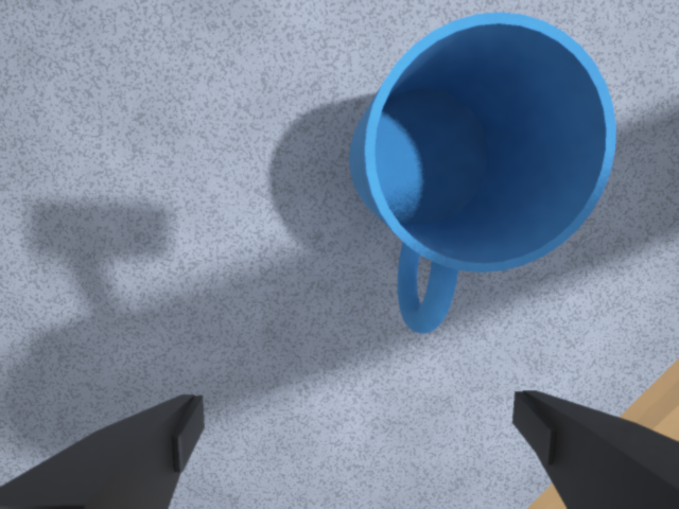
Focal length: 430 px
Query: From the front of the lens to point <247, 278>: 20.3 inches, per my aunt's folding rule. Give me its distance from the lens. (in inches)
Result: 20.3
